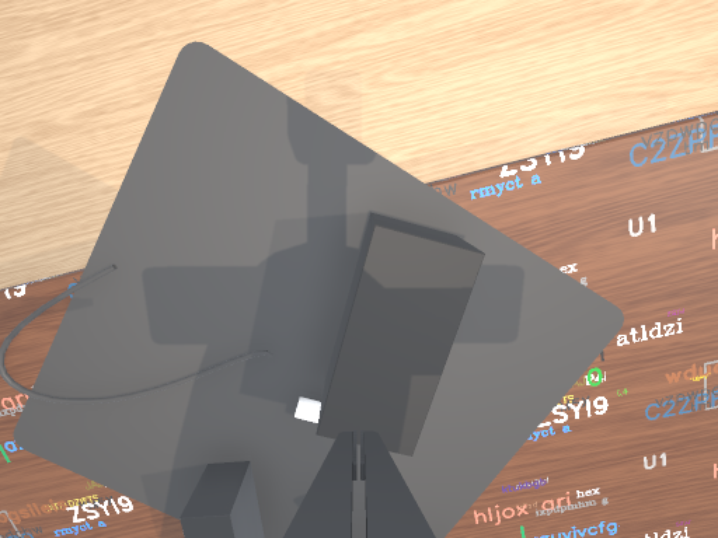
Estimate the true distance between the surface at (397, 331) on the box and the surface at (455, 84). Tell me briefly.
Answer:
I'd say 0.795 m.
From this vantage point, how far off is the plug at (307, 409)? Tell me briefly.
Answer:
Roughly 0.335 m from the viewpoint.
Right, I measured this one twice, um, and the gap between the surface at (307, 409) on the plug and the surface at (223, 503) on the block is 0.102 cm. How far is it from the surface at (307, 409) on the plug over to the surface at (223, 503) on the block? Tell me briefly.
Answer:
That 0.102 cm doesn't fit this picture. I'd estimate 0.102 m.
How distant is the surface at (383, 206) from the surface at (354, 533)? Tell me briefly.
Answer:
They're about 0.336 m apart.
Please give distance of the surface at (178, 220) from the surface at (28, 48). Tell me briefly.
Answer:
~0.927 m
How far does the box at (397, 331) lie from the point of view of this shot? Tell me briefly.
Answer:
I'd say 0.247 m.
